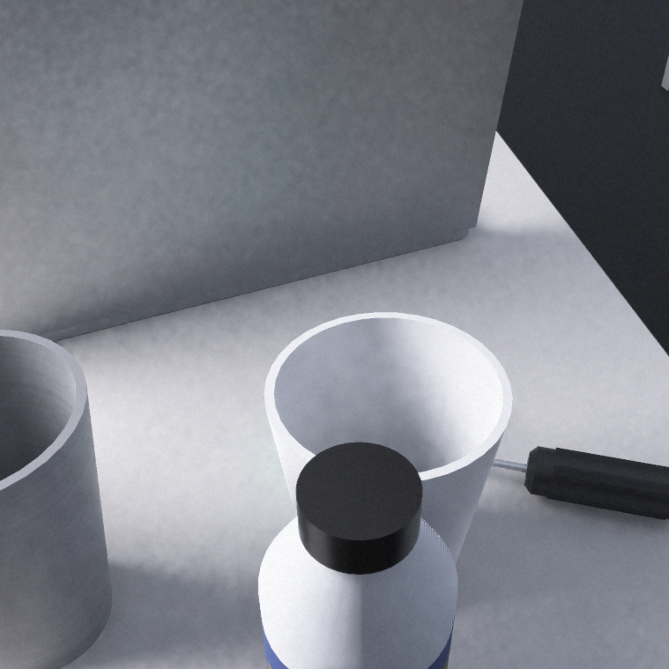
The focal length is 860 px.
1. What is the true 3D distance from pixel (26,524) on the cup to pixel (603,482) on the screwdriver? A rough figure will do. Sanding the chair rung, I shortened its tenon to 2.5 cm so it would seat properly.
21 cm
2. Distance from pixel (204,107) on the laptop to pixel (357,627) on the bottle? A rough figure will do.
24 cm
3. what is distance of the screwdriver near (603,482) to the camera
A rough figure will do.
33 cm
